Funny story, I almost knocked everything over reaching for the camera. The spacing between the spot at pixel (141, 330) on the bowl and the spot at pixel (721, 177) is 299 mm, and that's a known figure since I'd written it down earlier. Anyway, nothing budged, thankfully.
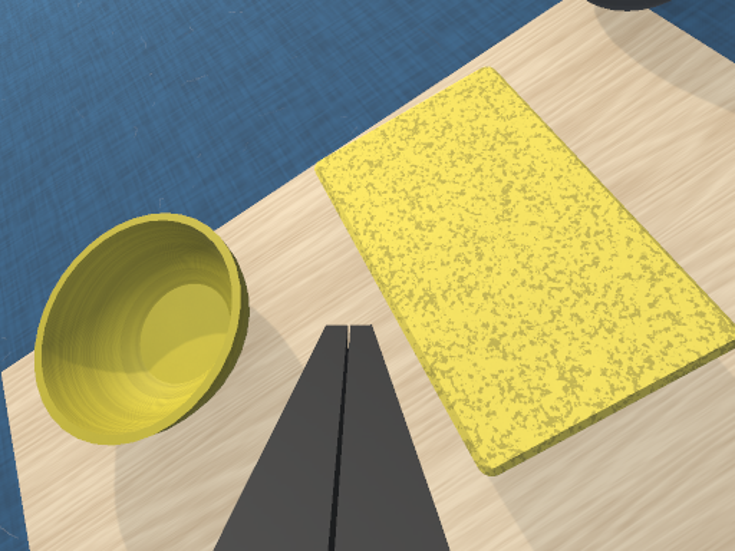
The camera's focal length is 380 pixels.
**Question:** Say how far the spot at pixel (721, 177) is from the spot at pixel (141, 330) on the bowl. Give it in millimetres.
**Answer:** According to the information above, 299 mm.

